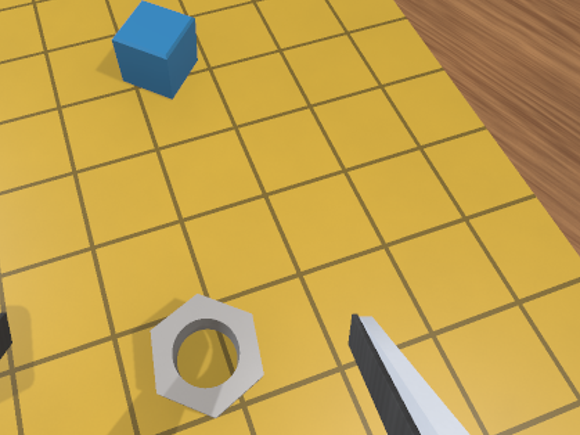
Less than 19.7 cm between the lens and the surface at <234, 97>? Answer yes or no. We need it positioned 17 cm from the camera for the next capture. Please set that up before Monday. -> no
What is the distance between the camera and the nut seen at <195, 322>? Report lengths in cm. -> 16.2
